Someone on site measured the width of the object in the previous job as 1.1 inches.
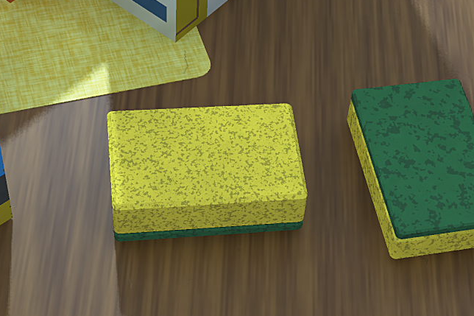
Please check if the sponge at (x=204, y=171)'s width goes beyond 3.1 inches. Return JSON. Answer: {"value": false}
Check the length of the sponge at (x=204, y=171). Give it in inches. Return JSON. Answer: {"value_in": 3.7}
